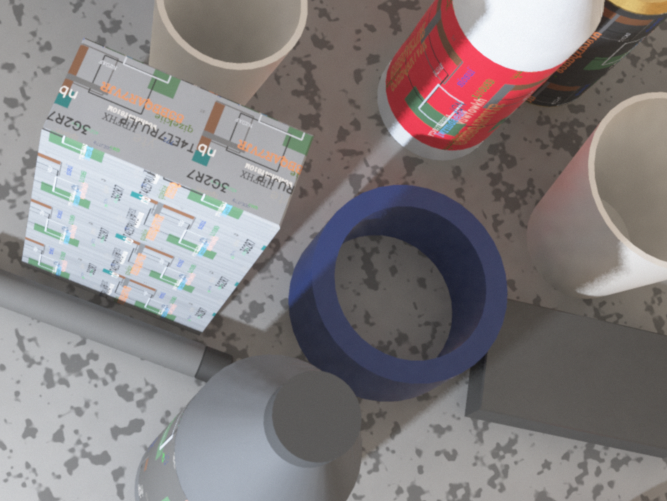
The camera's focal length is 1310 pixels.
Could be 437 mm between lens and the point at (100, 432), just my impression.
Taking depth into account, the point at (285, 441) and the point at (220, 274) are 138 mm apart.
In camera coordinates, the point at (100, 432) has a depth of 612 mm.
